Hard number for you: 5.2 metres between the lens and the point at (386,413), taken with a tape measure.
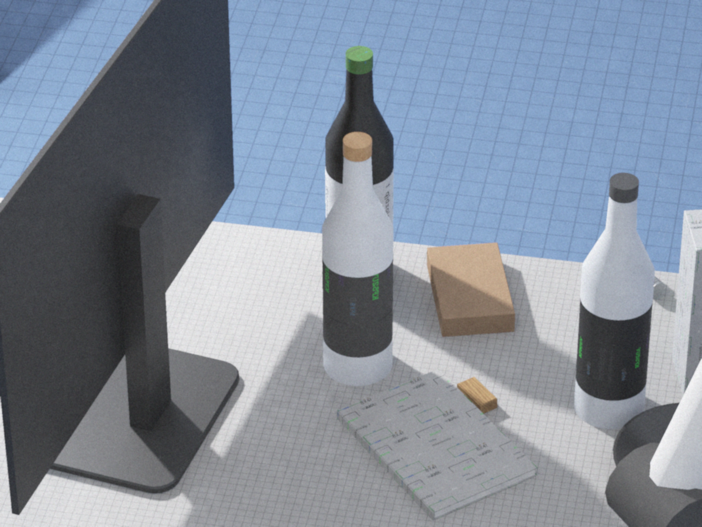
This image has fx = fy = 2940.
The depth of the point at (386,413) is 5.2 metres.
